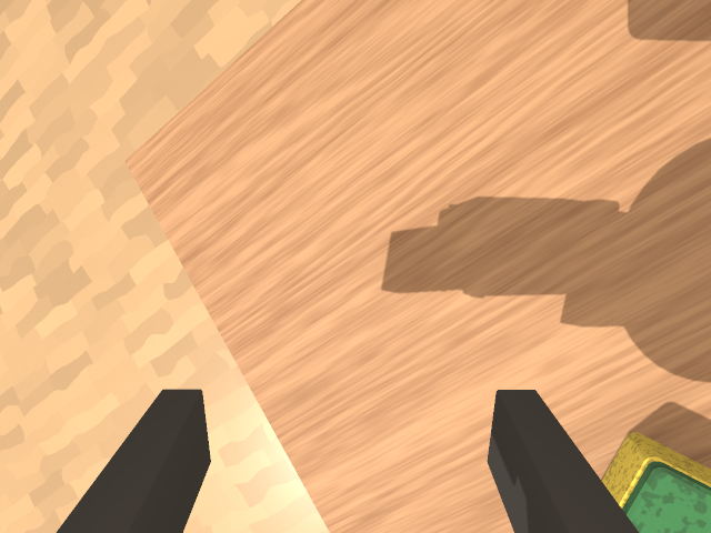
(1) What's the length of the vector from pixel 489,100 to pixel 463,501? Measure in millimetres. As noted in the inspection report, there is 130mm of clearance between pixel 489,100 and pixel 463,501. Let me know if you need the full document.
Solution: 130mm
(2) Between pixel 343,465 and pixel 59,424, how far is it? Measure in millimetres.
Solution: 135mm
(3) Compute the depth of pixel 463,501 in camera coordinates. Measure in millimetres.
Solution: 150mm
